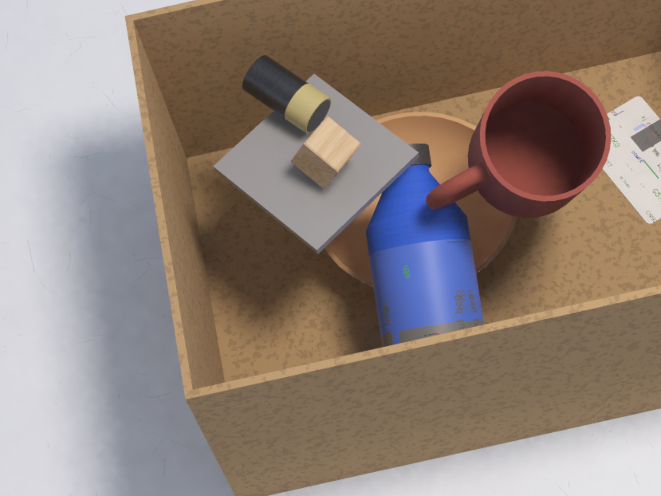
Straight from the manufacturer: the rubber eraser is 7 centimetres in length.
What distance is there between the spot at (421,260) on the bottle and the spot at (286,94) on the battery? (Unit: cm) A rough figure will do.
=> around 13 centimetres
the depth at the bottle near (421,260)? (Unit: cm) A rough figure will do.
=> around 103 centimetres
